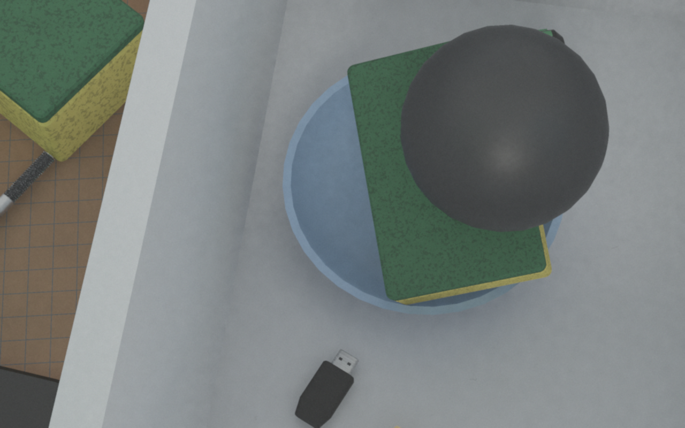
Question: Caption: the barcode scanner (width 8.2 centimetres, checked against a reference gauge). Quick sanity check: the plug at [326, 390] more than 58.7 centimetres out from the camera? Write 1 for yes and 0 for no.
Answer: 0

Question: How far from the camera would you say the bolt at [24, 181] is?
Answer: 50.3 centimetres.

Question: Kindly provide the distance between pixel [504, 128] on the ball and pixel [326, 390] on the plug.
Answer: 13.7 centimetres.

